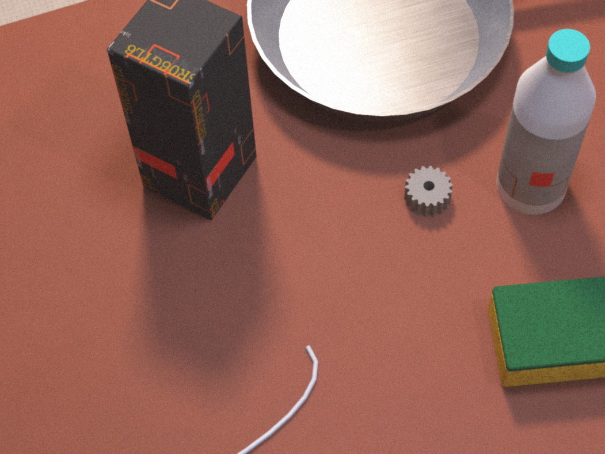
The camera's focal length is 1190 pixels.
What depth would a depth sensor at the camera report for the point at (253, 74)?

109.4 centimeters

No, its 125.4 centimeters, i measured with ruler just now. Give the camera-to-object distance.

125.4 centimeters

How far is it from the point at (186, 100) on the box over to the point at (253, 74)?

26.8 centimeters

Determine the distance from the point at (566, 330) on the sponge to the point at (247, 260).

30.7 centimeters

